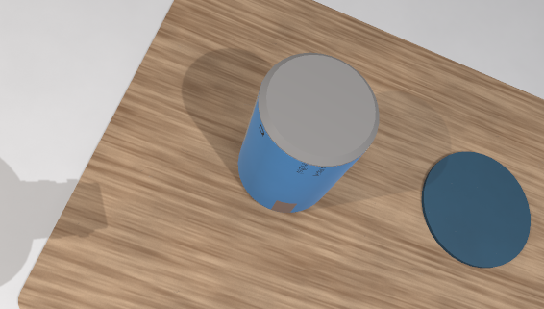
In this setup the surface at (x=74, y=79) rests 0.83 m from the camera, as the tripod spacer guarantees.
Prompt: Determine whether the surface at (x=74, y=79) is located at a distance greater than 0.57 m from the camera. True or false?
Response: true

